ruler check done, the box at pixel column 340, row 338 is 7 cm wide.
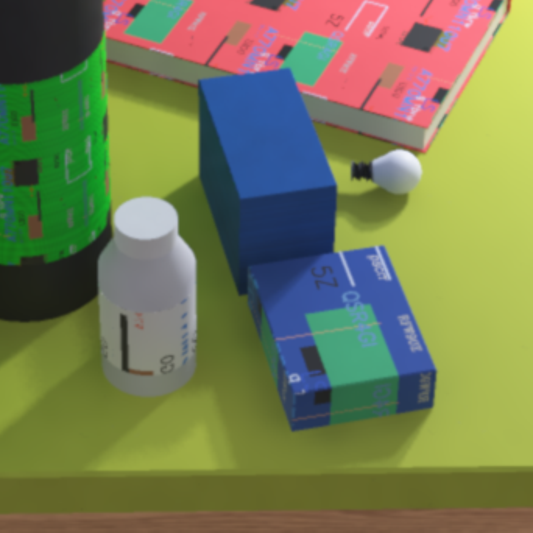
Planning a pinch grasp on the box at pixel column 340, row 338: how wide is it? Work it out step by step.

Physical size = 7.0 cm (as stated)
There's nothing to calculate: the width is 7.0 cm.
